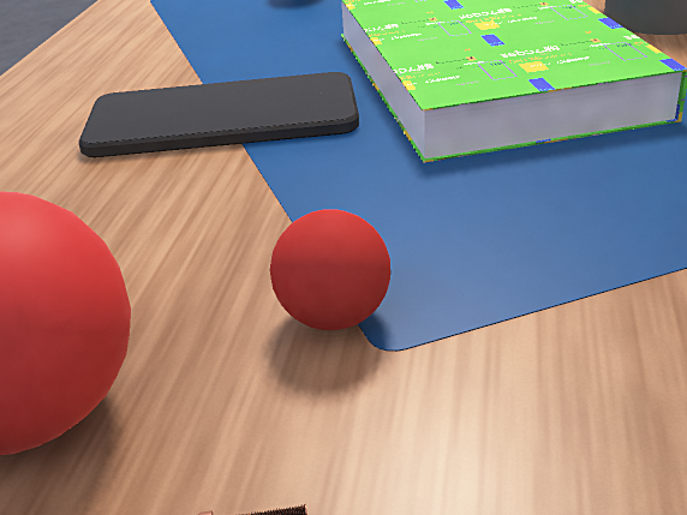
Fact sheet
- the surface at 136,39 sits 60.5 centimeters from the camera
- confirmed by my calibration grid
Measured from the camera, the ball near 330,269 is 28.6 centimeters away.
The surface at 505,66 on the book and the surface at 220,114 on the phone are 15 centimeters apart.
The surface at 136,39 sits 60.5 centimeters from the camera.
